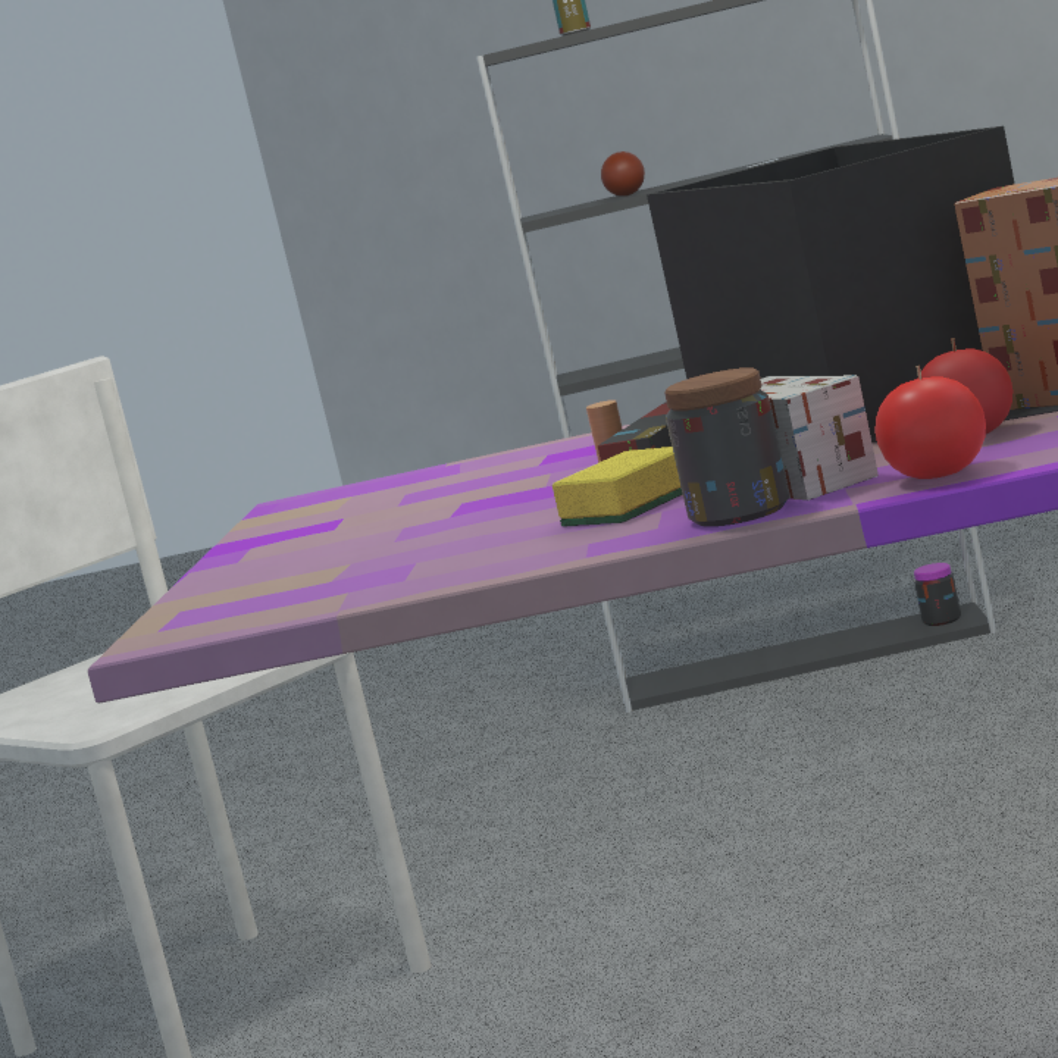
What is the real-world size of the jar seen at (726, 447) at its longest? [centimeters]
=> 11 cm.
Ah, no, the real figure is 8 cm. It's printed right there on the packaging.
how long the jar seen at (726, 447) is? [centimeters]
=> 8 cm.
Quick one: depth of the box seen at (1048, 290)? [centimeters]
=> 130 cm.
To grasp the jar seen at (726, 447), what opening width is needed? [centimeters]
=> 5 cm.
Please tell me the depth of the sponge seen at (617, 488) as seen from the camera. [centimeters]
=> 128 cm.
